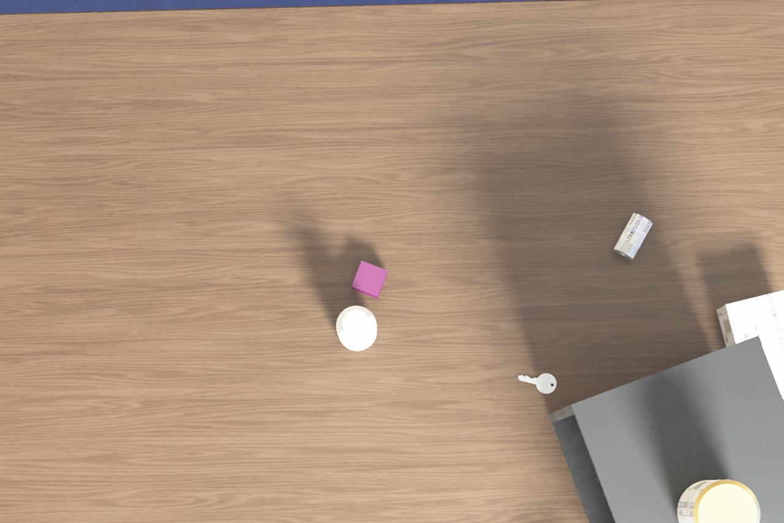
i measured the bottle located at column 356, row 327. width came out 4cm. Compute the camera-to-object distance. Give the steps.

Actual span = 4.0 cm, as given
Opposite edges: (337, 330), (375, 325)
Span in pixels = √((375 − 337)² + (330 − 325)²) = 38 px
Focal length ≈ 2090 px
Distance = focal length × actual span ÷ span in pixels = 2090 × 4.0 ÷ 38 = 220.0 cm
